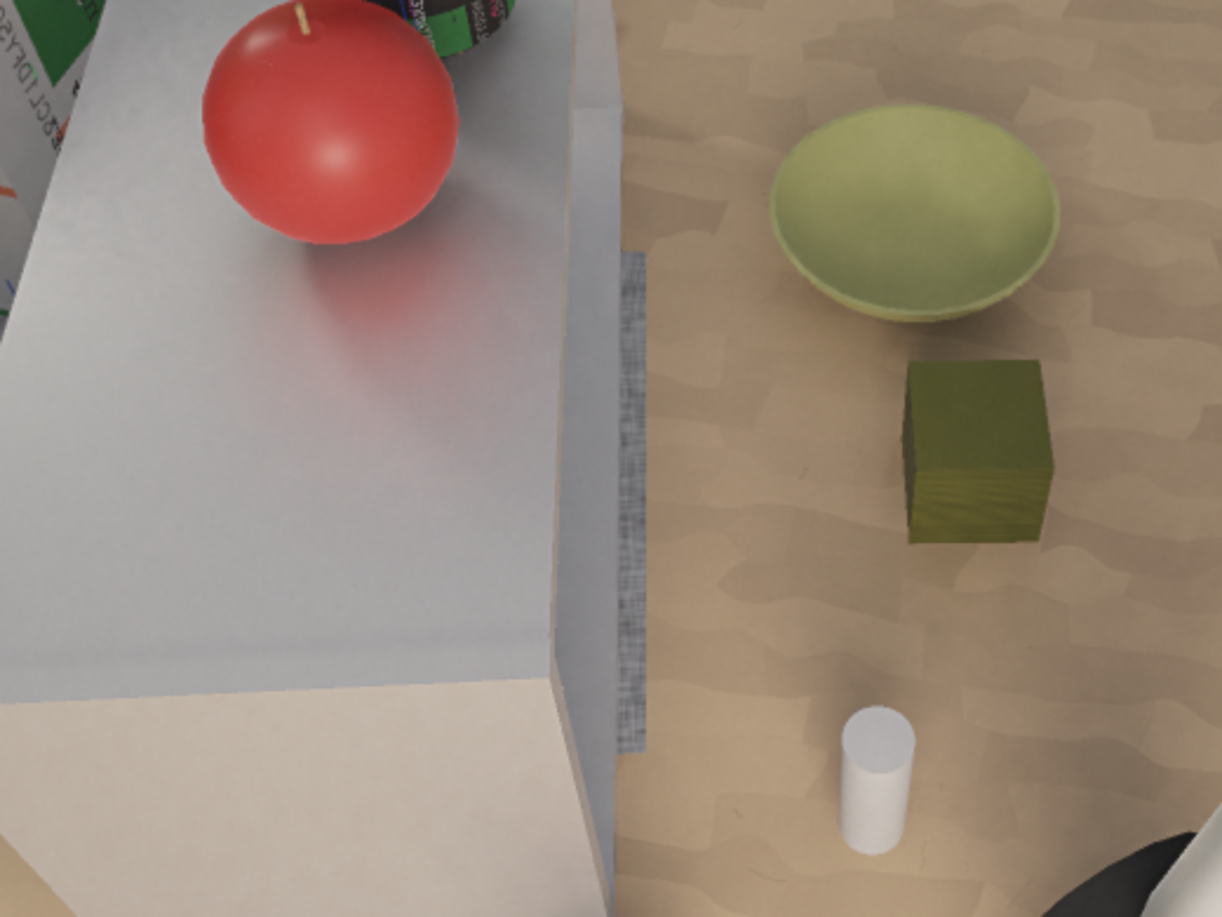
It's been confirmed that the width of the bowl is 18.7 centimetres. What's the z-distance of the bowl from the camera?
114 centimetres.

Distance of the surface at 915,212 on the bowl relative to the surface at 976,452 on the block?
26.1 centimetres.

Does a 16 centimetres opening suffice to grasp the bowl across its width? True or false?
False.

